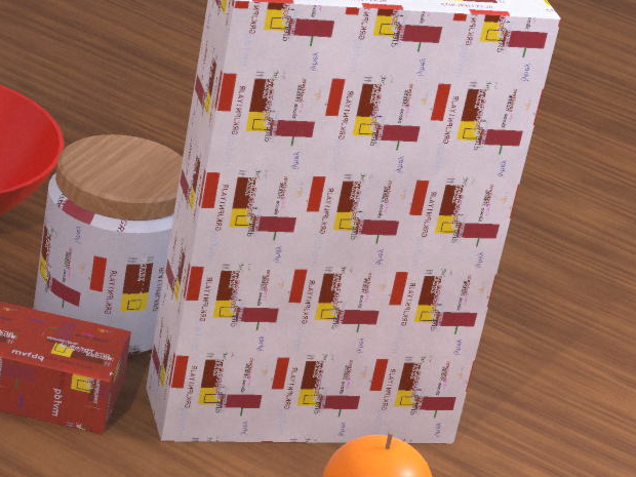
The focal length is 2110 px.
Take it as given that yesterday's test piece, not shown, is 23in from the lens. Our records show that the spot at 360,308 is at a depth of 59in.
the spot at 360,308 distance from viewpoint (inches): 59
